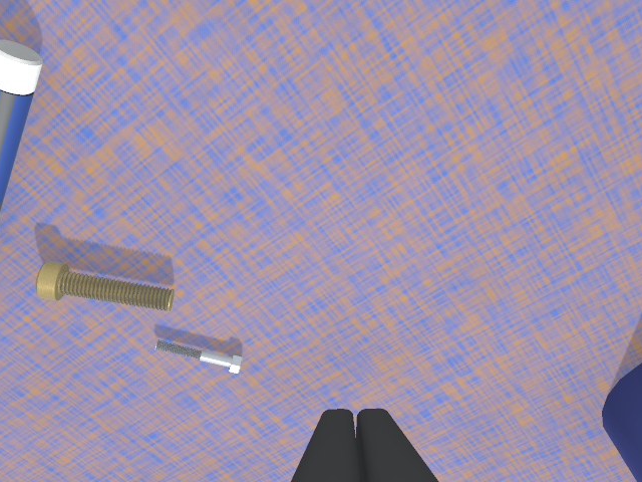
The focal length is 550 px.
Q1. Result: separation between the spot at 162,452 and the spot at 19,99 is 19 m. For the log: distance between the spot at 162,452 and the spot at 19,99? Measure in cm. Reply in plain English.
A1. That 19 m doesn't fit this picture. I'd estimate 18.9 cm.

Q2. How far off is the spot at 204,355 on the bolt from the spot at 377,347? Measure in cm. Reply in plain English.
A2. I'd say 8 cm.

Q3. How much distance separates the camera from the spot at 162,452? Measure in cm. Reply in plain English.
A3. That's 28.4 cm.

